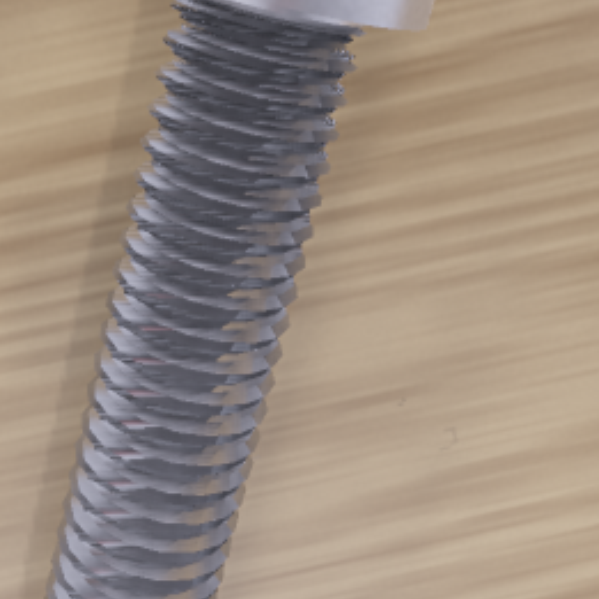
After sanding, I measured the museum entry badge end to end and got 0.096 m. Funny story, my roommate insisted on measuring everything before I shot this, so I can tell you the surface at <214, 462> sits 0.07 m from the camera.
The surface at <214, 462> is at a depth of 0.07 m.
